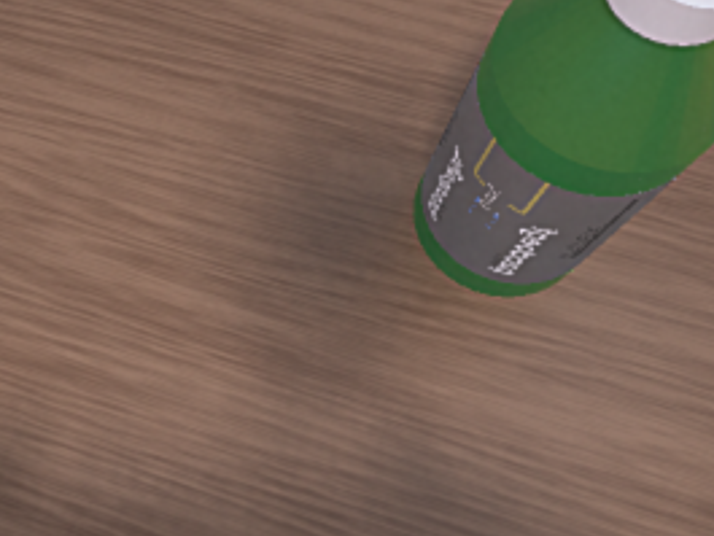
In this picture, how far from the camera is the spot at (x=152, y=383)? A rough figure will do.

About 30 cm.

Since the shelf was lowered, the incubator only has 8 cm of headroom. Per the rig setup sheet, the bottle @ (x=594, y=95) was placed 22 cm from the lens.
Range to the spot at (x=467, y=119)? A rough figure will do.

About 26 cm.

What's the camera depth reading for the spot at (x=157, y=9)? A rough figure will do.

About 34 cm.

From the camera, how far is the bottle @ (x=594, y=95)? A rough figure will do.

22 cm.

